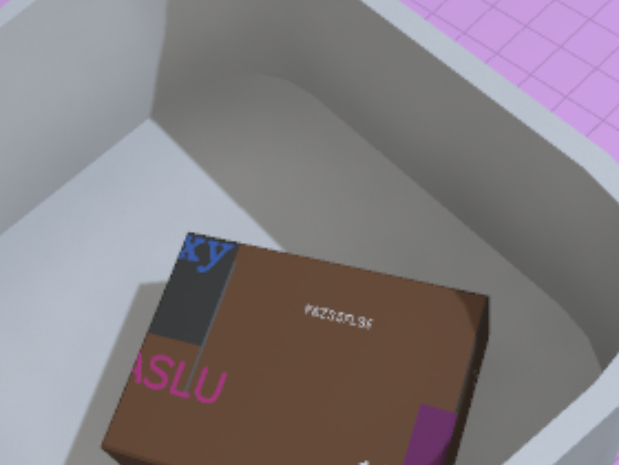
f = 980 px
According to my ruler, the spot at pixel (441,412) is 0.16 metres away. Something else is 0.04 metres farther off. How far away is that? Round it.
0.2 metres

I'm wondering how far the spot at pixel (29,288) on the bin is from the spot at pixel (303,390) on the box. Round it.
0.07 metres

